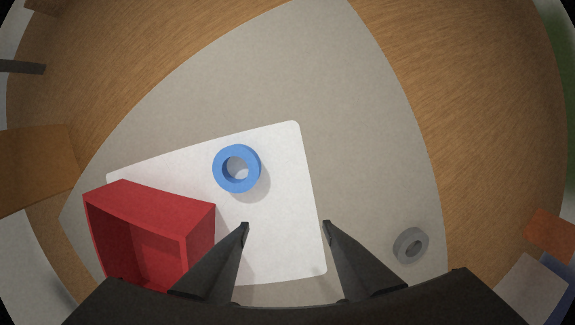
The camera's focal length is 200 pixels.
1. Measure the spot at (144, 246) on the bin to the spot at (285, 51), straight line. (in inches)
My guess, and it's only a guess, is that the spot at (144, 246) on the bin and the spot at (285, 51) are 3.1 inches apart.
approximately 15.1 inches
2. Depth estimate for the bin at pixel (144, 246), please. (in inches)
approximately 10.4 inches
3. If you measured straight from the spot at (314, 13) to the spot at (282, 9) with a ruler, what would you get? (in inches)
approximately 1.6 inches
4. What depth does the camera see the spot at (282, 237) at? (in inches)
approximately 10.1 inches
